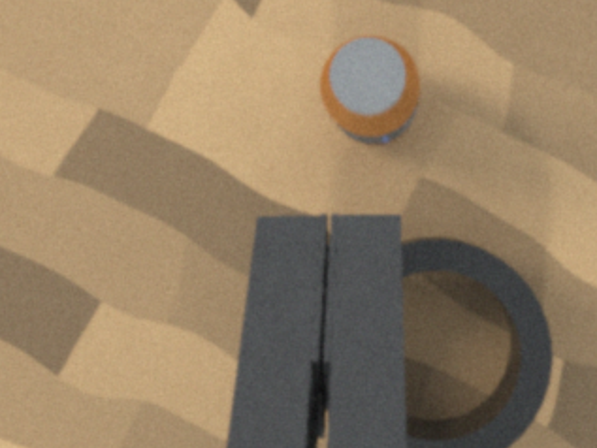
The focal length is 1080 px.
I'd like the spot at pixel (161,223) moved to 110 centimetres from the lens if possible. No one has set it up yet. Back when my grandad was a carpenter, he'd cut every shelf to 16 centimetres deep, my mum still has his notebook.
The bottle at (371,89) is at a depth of 42.1 centimetres.
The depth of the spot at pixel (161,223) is 54.6 centimetres.
